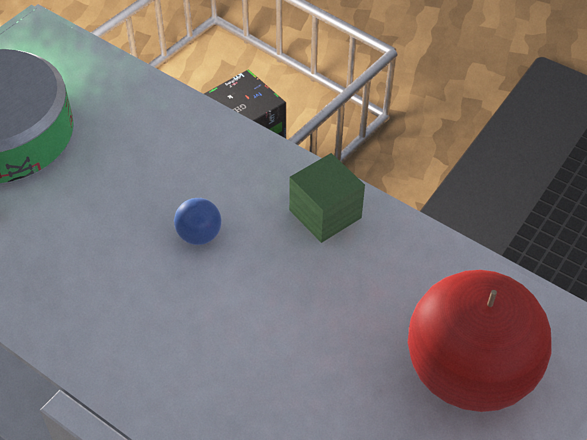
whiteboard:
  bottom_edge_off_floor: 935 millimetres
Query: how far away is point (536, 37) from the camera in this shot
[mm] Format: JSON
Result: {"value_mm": 1204}
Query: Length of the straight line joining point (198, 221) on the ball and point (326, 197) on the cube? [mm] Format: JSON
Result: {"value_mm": 70}
